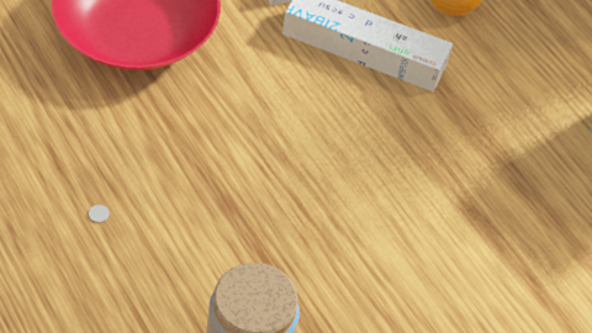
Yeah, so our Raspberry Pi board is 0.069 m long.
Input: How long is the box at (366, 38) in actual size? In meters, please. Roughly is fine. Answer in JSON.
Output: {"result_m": 0.2}
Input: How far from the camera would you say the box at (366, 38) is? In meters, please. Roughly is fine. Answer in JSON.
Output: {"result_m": 1.4}
